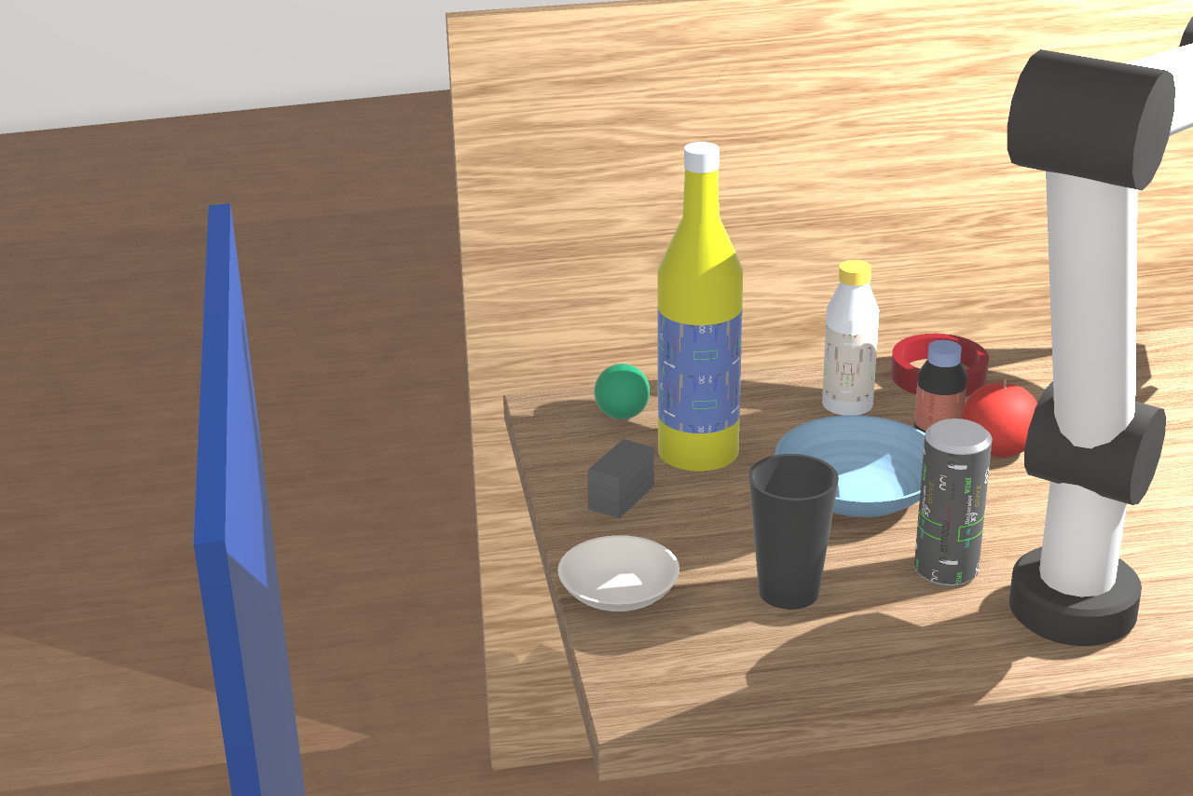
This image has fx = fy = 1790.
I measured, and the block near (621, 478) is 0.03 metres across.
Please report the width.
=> 0.03 metres.
